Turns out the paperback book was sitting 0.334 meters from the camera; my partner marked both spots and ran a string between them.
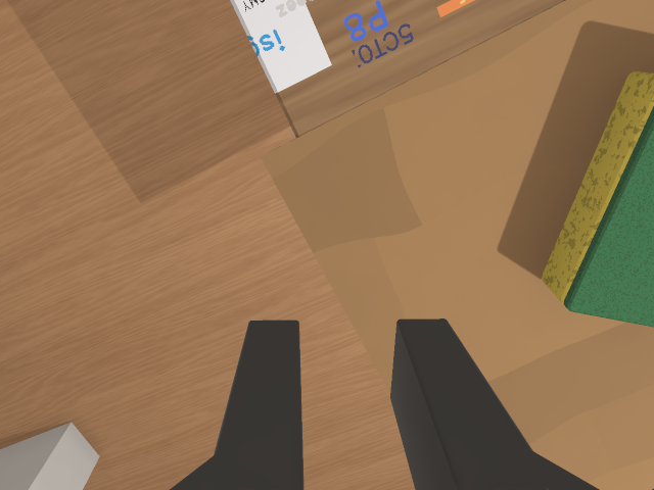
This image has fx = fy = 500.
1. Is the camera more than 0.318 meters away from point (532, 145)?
no
